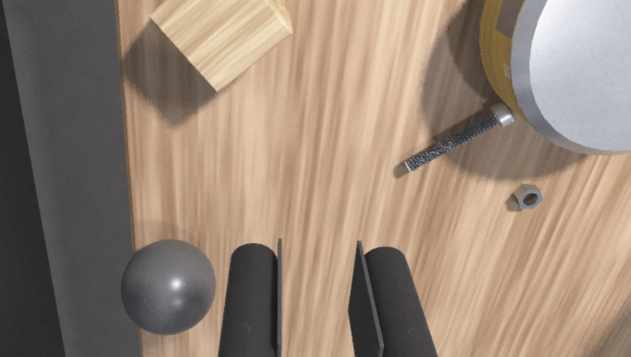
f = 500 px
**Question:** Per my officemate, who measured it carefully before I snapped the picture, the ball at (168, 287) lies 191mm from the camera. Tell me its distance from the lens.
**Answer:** 191mm

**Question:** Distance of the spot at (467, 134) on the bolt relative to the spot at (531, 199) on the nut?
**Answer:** approx. 49mm

